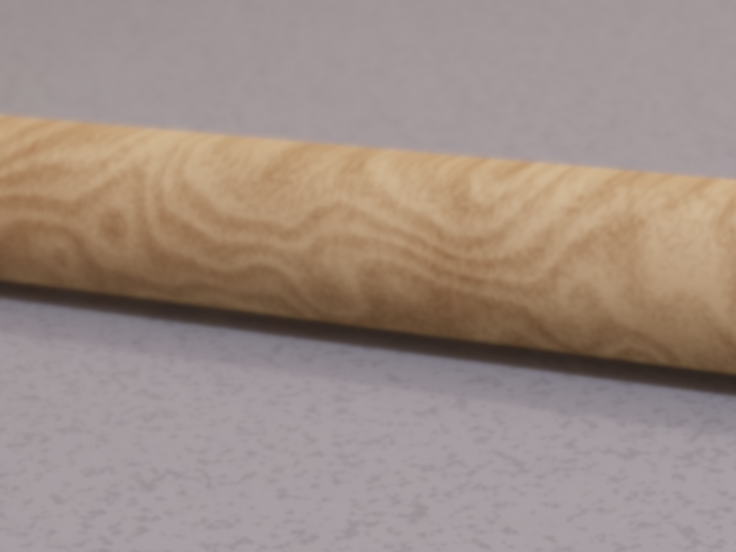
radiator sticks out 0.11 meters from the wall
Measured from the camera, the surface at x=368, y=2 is 0.59 meters away.
